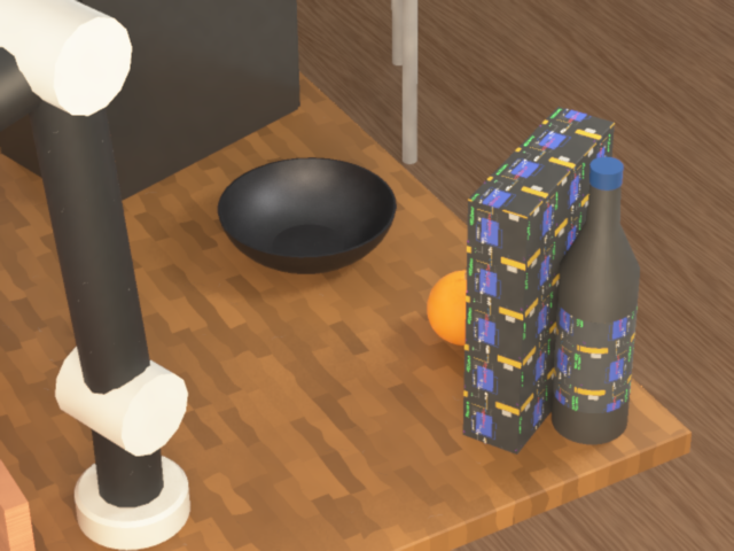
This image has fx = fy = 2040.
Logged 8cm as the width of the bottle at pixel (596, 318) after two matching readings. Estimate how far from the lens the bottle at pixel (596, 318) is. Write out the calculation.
Actual size = 8.0 cm, as given
Endpoints: (557, 298), (636, 303)
Size in pixels = sqrt((636 - 557)^2 + (303 - 298)^2) = 79 px
Depth = focal length * actual size / size in pixels = 2040 * 8.0 / 79 = 206.6 cm
